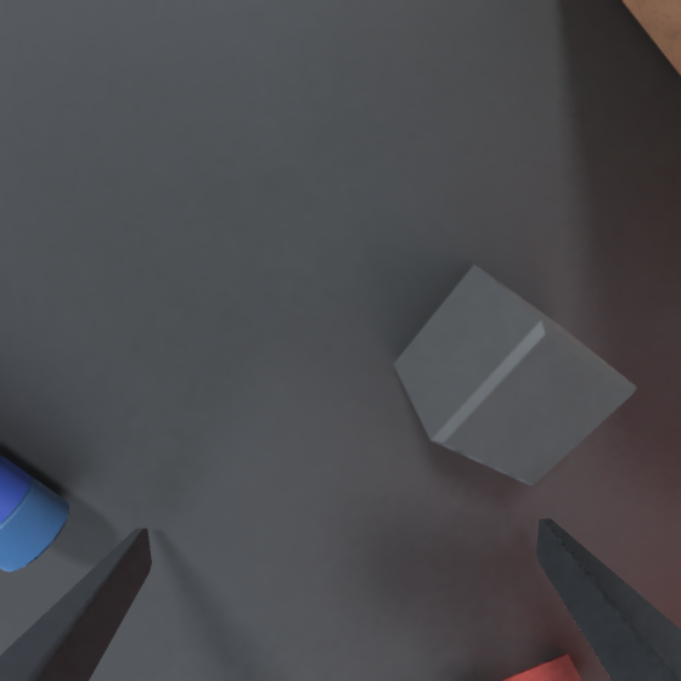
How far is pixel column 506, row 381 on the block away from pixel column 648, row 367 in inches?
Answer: 2.9
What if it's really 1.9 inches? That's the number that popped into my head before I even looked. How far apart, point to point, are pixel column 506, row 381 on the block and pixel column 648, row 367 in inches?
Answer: 2.9
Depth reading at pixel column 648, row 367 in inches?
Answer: 4.9
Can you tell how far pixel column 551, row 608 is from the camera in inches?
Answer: 7.4
